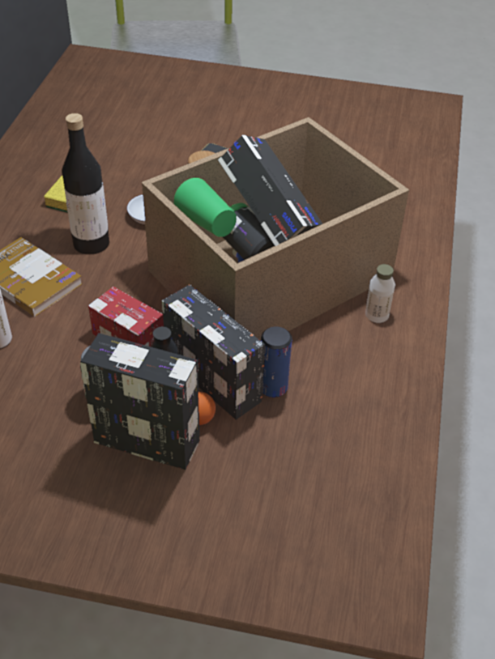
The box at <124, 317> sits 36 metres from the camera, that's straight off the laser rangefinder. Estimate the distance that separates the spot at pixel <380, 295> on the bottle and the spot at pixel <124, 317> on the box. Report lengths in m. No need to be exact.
I'd say 0.5 metres.

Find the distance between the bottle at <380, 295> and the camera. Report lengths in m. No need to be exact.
The camera is 1.6 metres from the bottle at <380, 295>.

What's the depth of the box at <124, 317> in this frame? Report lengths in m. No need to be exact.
It looks closer to 1.6 metres, so I'd double-check that 36 metres.

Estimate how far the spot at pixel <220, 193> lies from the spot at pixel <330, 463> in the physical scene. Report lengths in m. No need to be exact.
Just about 0.6 metres.

